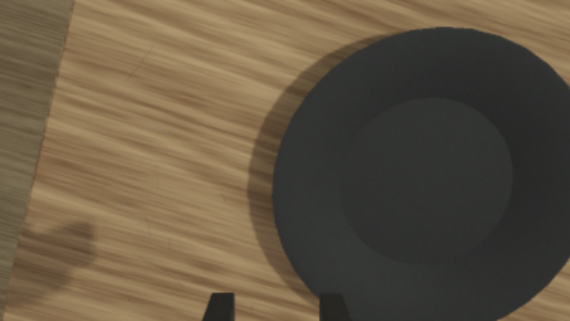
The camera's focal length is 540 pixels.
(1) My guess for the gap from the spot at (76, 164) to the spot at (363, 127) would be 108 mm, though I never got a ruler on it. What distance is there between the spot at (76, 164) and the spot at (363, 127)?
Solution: 142 mm
